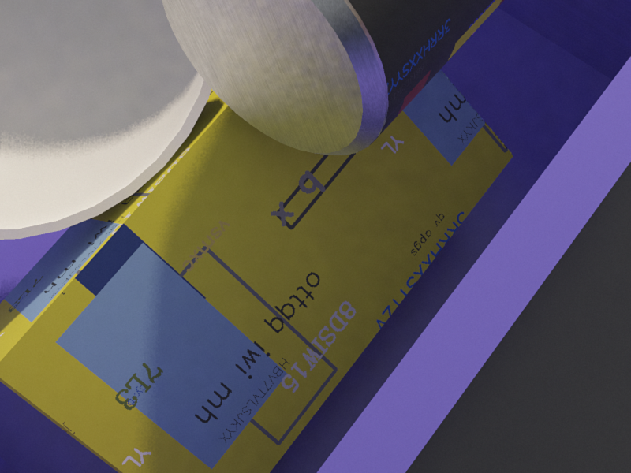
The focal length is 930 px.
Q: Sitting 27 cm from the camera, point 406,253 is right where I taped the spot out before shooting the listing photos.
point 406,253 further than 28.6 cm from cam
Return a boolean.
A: false
